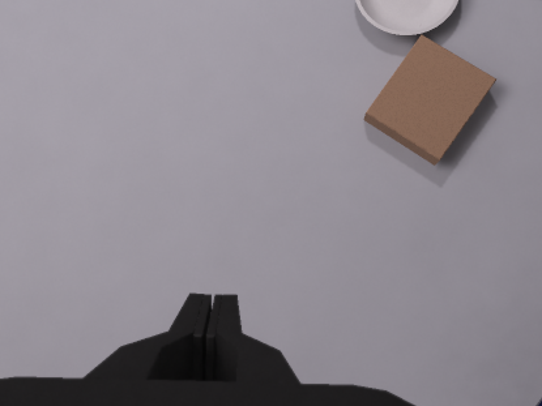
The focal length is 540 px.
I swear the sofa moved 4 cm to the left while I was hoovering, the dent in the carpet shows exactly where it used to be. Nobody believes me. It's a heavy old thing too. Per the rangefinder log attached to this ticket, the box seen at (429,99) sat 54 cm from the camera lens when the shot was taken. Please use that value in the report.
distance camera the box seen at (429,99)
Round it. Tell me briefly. Based on your figure, 54 cm.
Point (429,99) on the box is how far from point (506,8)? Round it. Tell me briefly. Straight line: 14 cm.
